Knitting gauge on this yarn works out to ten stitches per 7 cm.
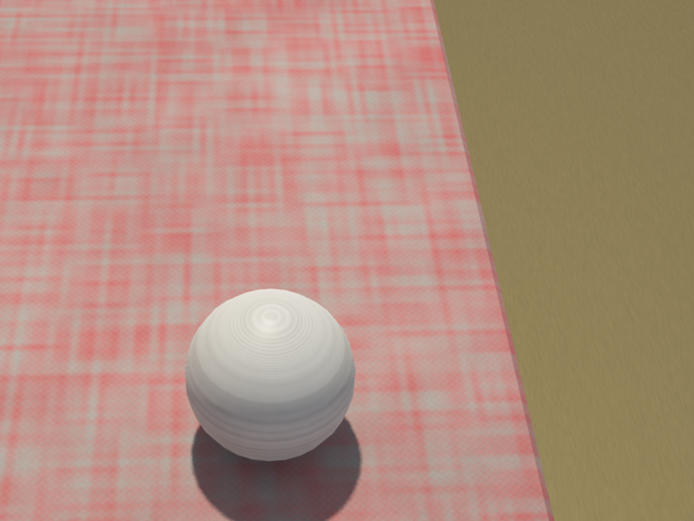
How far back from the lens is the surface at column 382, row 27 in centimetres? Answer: The range from the camera to the surface at column 382, row 27 is 45.8 centimeters.
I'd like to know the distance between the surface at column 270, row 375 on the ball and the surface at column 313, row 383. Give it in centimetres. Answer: The direct distance between the surface at column 270, row 375 on the ball and the surface at column 313, row 383 works out to 1.1 centimeters.
